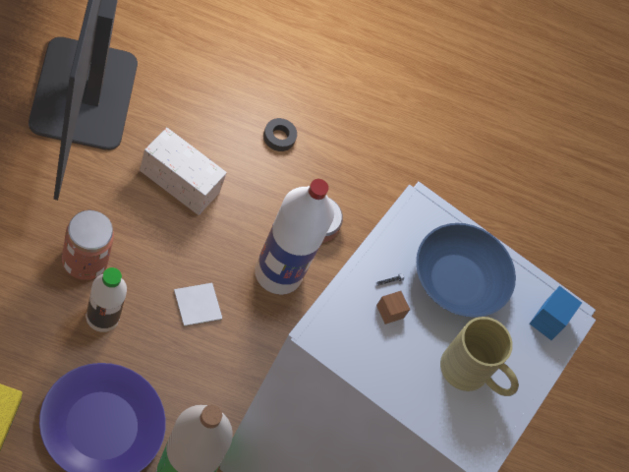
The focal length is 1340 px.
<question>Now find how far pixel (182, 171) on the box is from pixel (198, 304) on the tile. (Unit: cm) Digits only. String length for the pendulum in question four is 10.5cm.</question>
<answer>24</answer>
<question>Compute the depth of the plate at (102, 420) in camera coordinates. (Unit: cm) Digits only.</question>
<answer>219</answer>
